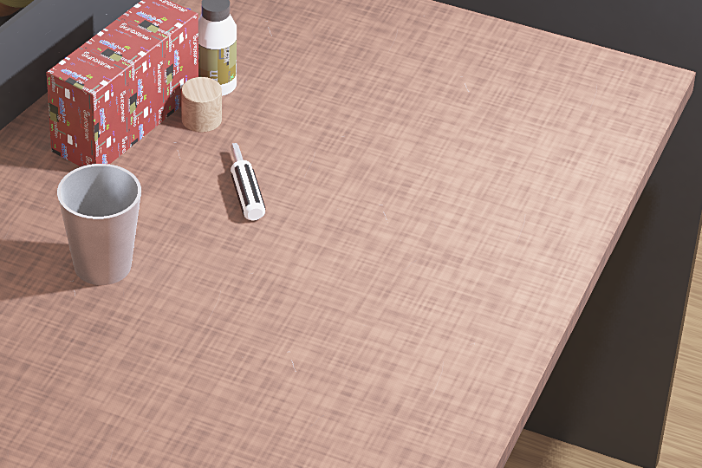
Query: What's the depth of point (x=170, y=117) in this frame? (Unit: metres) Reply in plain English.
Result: Seen from the camera, point (x=170, y=117) lies at a depth of 2.47 m.
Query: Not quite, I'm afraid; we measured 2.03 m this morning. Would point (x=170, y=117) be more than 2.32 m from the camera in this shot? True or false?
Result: false
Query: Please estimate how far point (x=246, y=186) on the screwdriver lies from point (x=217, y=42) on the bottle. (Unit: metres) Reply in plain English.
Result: Going straight from point (x=246, y=186) on the screwdriver to point (x=217, y=42) on the bottle covers 0.15 m.
